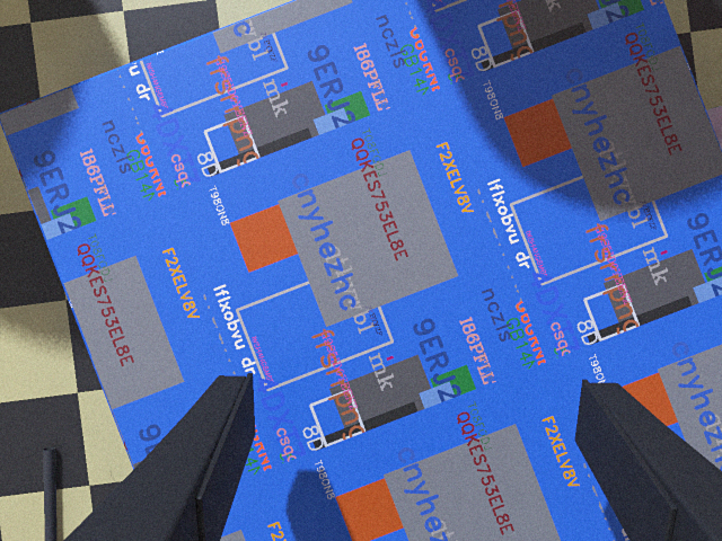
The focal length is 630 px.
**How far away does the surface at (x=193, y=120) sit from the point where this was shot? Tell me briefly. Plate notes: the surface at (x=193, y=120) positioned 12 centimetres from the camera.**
In camera coordinates, the surface at (x=193, y=120) has a depth of 12 centimetres.

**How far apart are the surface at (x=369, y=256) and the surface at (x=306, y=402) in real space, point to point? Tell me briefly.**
Going straight from the surface at (x=369, y=256) to the surface at (x=306, y=402) covers 3 centimetres.

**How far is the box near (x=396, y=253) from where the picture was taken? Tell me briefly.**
The camera sees the box near (x=396, y=253) at a depth of 12 centimetres.

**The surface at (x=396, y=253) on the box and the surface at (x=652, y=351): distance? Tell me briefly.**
The surface at (x=396, y=253) on the box and the surface at (x=652, y=351) are 5.2 centimetres apart.

